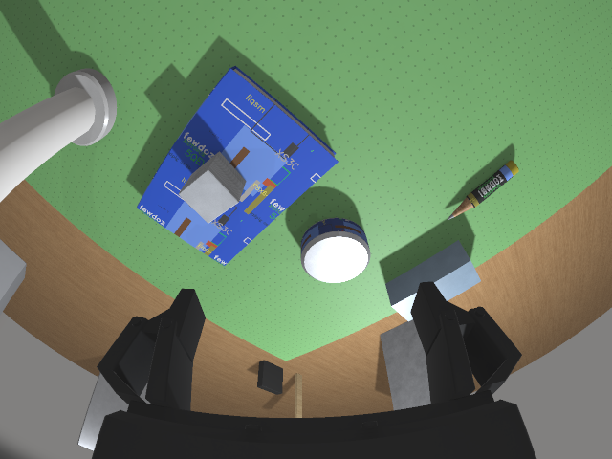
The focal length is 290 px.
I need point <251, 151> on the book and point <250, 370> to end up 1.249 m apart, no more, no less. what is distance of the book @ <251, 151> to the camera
0.269 m

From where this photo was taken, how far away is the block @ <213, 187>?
0.246 m

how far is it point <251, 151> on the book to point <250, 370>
2.62 m

